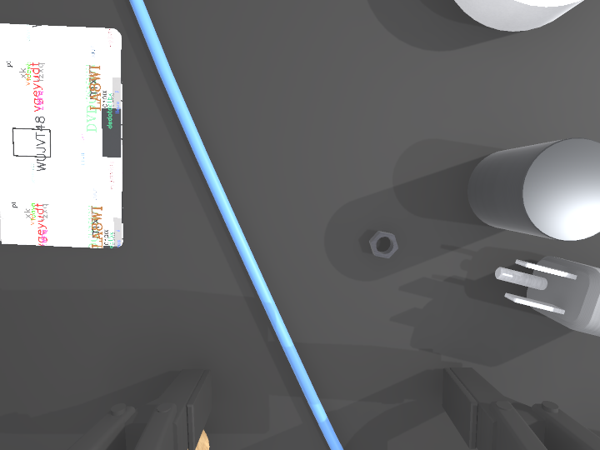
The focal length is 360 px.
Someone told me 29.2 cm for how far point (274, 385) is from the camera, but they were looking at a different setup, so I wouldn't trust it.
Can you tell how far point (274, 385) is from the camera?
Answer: approx. 15.4 cm
